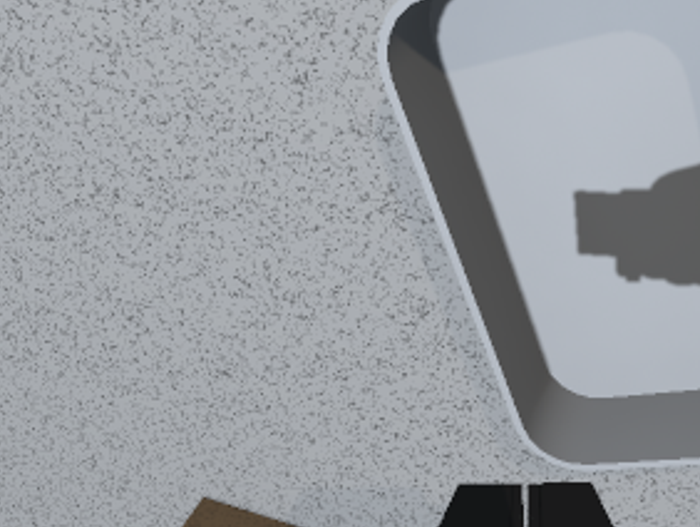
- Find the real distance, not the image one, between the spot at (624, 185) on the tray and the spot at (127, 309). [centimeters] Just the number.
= 20.6
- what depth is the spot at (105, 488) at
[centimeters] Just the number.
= 42.9
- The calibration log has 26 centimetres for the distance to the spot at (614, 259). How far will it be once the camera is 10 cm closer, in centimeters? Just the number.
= 16
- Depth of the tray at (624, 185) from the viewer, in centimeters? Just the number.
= 24.6
